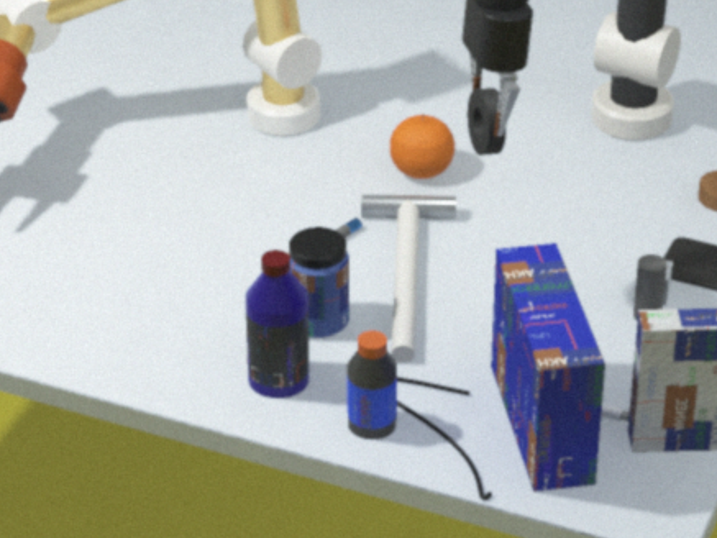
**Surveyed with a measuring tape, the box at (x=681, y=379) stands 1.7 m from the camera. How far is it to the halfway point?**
0.85 m.

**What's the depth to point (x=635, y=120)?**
About 2.08 m.

